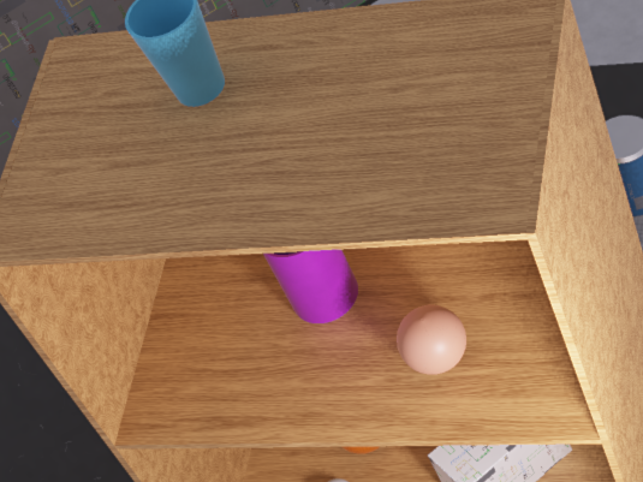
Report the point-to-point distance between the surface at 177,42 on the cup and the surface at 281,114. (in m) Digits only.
0.11

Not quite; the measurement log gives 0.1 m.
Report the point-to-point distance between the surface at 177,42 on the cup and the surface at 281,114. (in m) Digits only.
0.1

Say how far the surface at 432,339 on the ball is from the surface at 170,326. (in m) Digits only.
0.29

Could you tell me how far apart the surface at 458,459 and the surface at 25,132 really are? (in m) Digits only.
0.54

